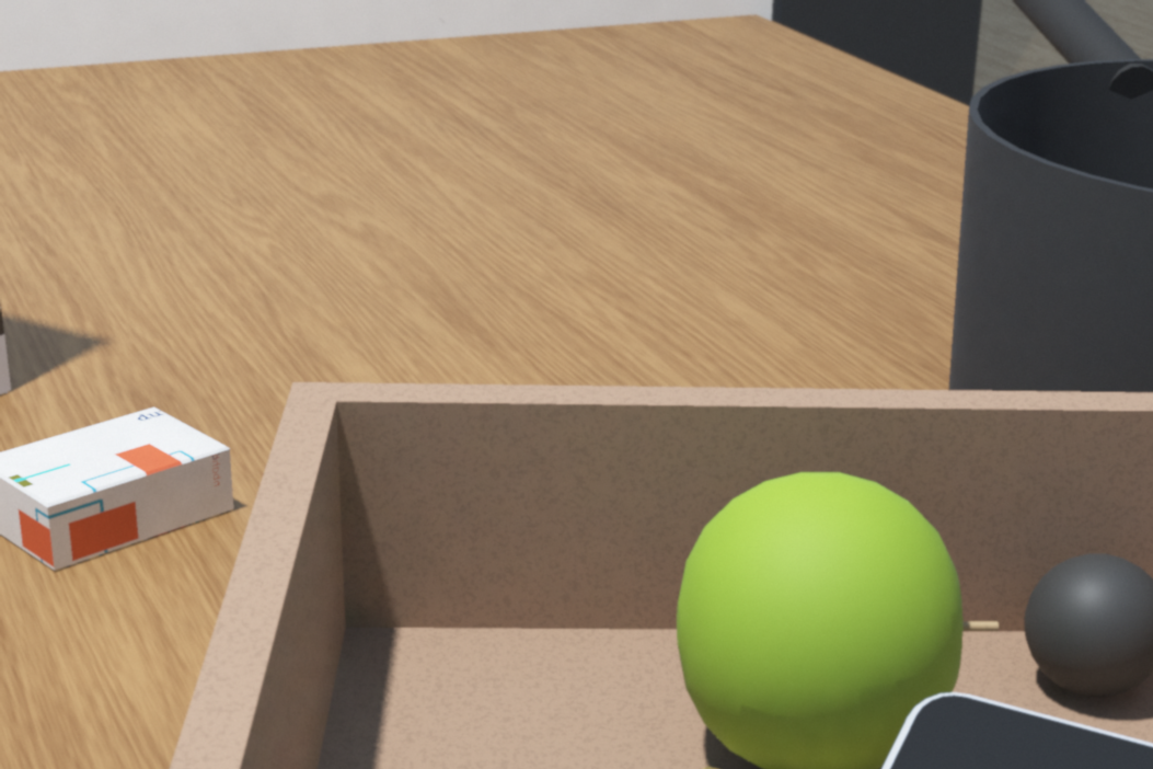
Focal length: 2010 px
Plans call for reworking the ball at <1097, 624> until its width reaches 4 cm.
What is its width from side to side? About 3.9 cm across.
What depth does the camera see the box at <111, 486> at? About 62.7 cm from the camera.
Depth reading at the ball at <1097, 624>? It's roughly 54.5 cm from the lens.
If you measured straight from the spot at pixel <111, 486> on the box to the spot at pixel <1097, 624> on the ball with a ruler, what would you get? 30.3 cm or so.
